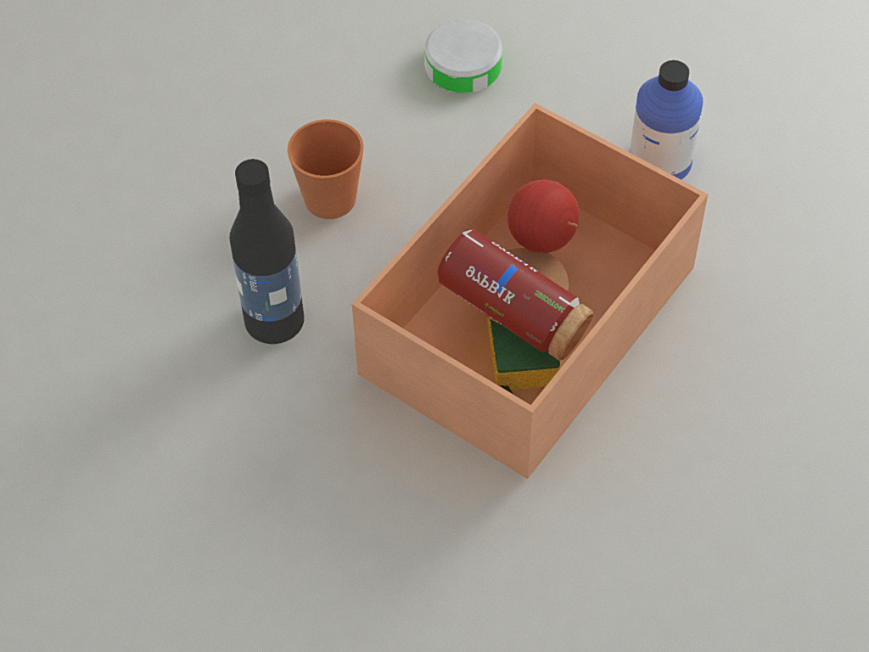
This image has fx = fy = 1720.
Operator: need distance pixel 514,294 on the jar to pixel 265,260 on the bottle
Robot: roughly 0.23 meters
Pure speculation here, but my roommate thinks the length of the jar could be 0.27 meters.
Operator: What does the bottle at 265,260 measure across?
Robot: roughly 0.06 meters
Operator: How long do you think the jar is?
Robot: roughly 0.15 meters
